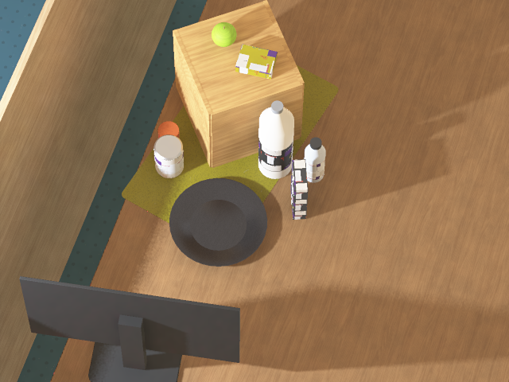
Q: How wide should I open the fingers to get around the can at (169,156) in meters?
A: 0.07 m
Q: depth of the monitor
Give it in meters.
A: 5.07 m
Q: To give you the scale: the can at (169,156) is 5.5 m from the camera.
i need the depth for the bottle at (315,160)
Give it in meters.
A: 5.48 m
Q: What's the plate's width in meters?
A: 0.25 m
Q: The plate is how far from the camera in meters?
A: 5.54 m
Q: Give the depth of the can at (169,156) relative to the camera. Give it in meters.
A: 5.5 m
